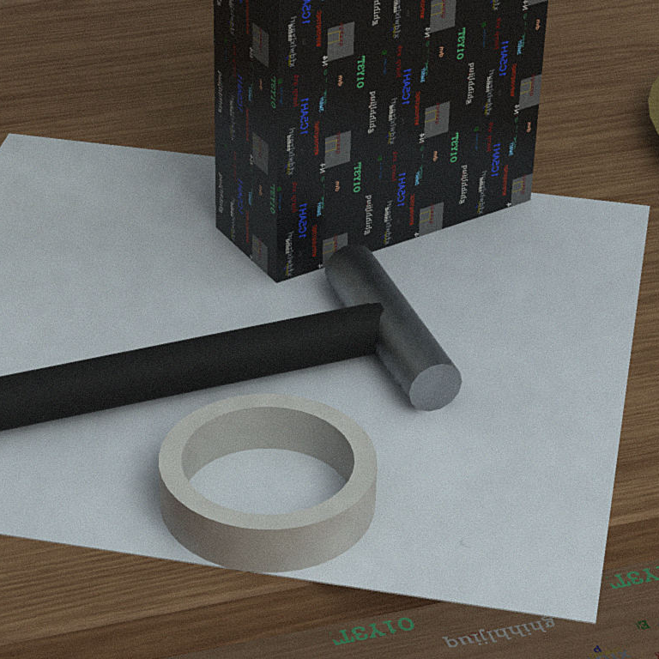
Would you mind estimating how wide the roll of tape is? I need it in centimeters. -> 9.3
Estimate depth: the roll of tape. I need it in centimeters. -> 88
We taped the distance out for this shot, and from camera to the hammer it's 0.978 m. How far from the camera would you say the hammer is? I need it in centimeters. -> 97.8
